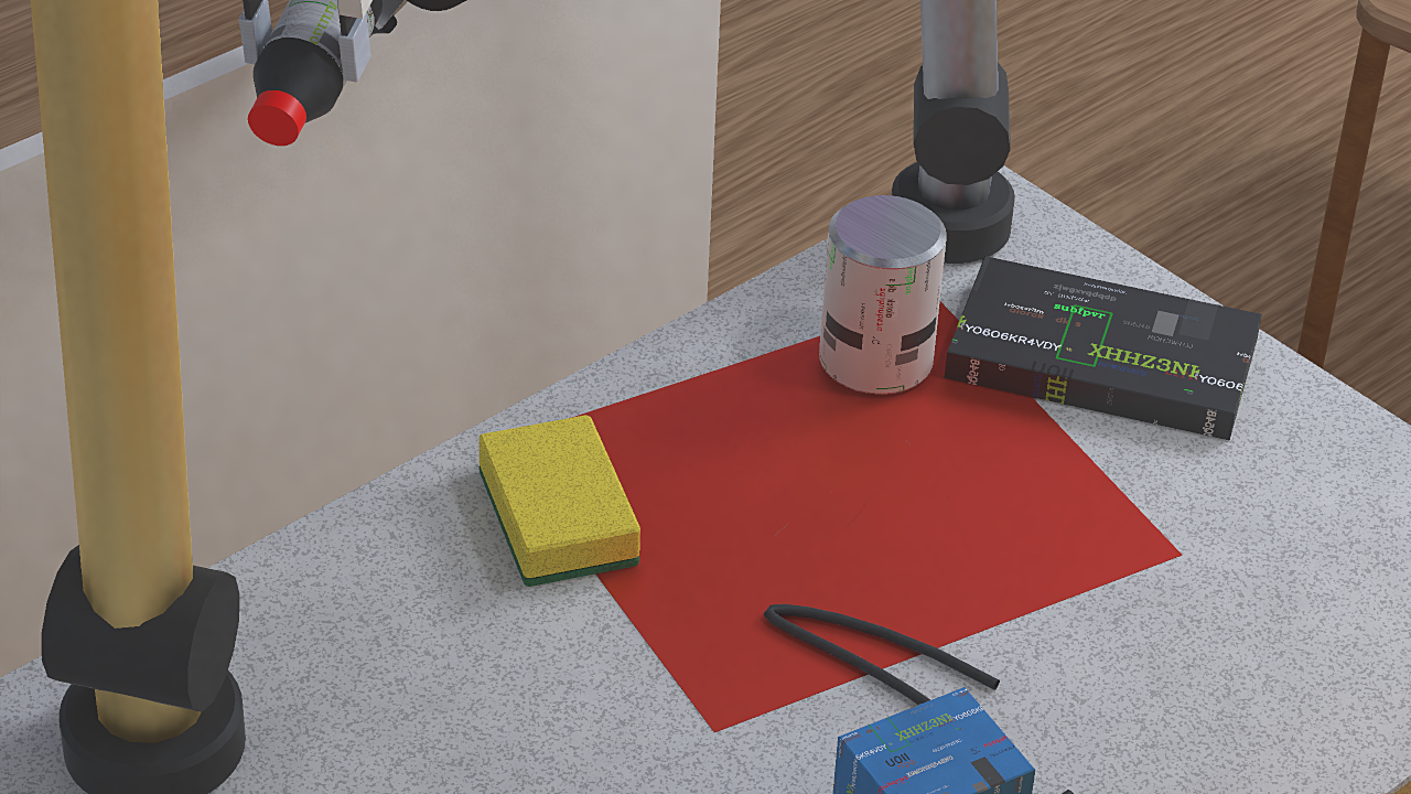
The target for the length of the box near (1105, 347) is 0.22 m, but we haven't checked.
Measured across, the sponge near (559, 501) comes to 0.08 m.
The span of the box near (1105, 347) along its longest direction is 0.19 m.
